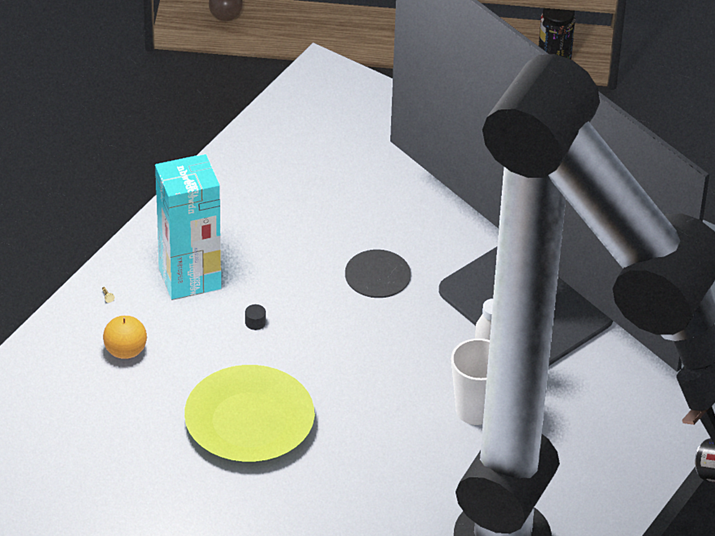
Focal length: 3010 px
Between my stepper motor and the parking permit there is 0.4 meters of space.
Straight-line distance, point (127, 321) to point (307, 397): 0.28 meters.
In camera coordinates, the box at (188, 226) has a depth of 4.25 meters.
